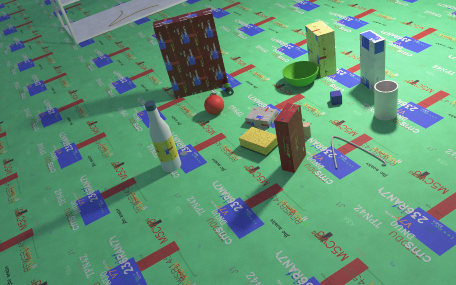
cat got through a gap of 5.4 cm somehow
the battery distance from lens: 162.2 cm
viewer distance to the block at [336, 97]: 144.6 cm
